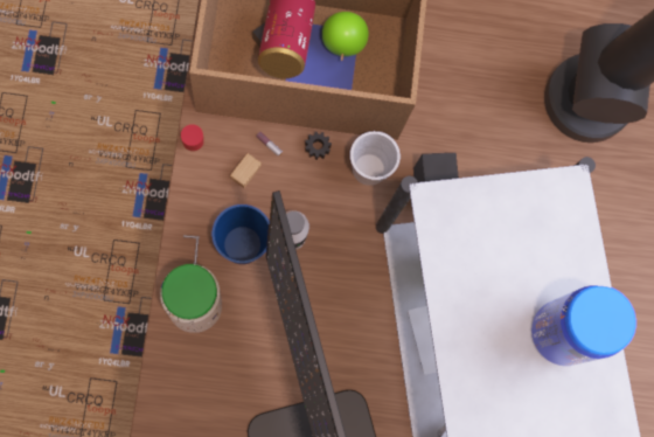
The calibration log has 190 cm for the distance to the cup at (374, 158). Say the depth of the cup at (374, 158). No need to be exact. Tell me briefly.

The distance between the lens and the cup at (374, 158) is 190 cm.

